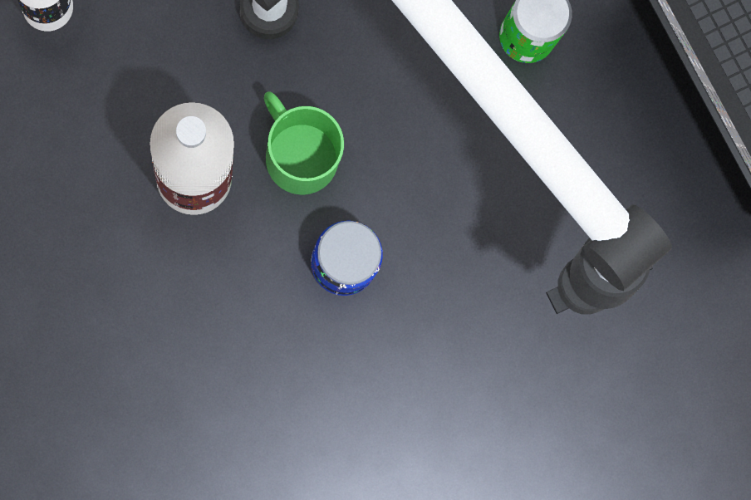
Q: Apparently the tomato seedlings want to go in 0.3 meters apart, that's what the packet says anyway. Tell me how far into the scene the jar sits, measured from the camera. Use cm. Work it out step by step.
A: Physical size ≈ 7.3 cm
Endpoints: (317, 243), (376, 273)
Apparent size = √((376 − 317)² + (273 − 243)²) = 66 px
Focal length ≈ 2090 px
Distance from the camera = focal length × physical size / apparent size = 2090 × 7.3 / 66 = 231.2 cm
